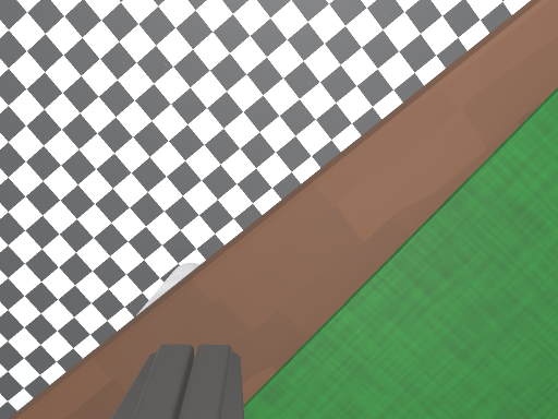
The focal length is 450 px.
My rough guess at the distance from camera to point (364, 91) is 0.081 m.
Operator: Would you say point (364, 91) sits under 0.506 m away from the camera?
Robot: no
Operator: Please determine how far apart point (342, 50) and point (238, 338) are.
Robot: Around 0.726 m.
